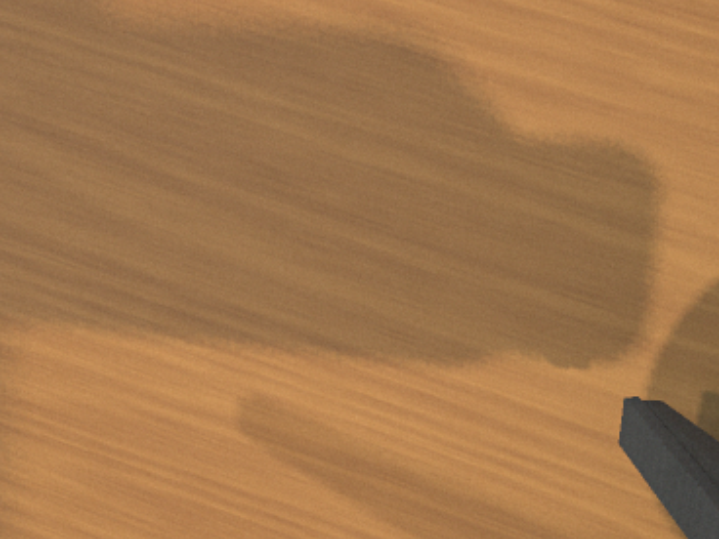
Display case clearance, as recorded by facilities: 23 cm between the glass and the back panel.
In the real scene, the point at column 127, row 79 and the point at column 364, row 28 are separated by 4.4 cm, point to point.
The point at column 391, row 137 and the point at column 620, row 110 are 3.7 cm apart.
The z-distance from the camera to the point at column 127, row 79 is 14.6 cm.
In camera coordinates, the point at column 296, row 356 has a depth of 15.5 cm.
